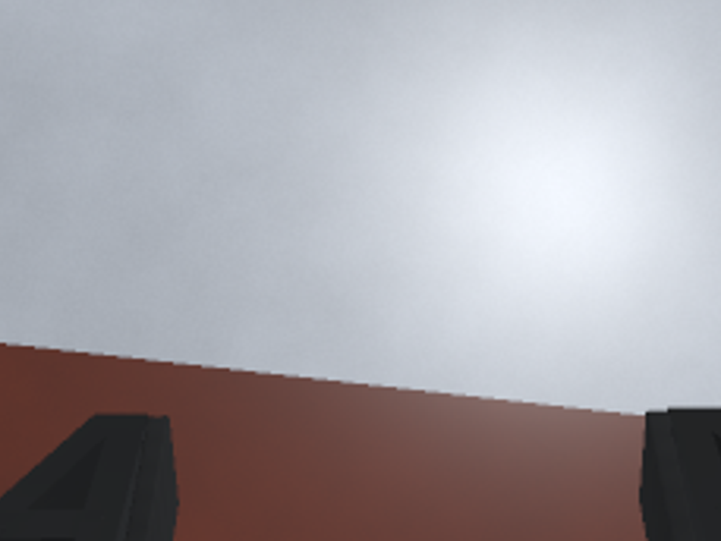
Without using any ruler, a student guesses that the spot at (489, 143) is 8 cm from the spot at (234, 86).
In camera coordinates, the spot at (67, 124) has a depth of 36.2 cm.
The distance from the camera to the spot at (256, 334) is 38.1 cm.
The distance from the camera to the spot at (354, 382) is 38.7 cm.
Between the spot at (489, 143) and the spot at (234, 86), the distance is 5.9 cm.
